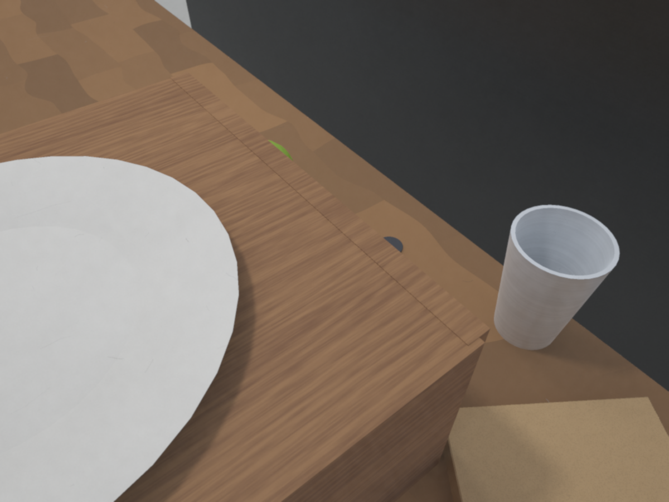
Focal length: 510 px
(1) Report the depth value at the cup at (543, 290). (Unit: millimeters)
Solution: Depth: 345 mm.
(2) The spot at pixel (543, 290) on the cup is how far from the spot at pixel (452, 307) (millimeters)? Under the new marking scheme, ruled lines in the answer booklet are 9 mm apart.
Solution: Estimated: 127 mm.
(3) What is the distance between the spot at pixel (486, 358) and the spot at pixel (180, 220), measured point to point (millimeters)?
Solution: I get 261 mm.
